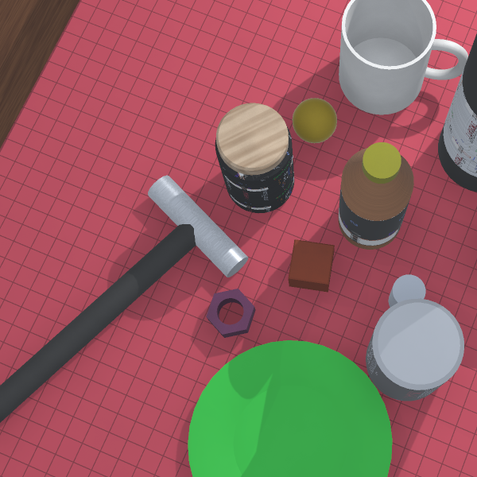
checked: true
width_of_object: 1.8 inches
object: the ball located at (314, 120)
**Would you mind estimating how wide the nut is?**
2 inches

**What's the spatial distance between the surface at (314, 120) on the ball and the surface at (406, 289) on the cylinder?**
7.9 inches

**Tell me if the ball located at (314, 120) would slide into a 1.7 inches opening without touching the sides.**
no

